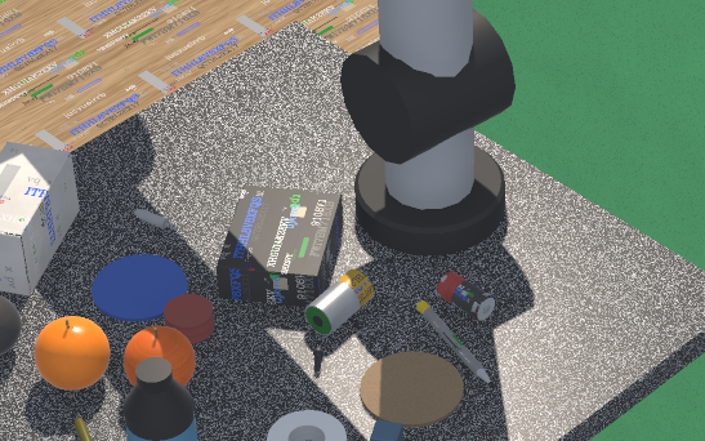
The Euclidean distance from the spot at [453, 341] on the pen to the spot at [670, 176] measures 0.41 m.
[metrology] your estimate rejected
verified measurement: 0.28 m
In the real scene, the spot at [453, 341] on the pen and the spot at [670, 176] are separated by 0.28 m, point to point.
